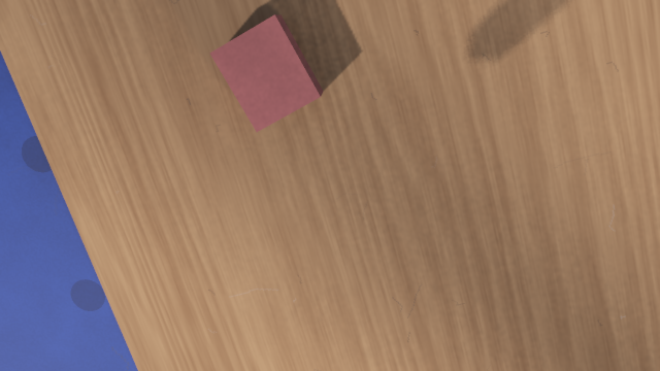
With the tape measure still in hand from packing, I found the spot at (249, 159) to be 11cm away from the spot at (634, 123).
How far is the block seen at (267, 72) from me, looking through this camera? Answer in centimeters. It's 14.8cm away.
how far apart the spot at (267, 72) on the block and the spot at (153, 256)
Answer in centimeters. I get 7.1cm.
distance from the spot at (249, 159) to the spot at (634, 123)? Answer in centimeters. I get 11cm.
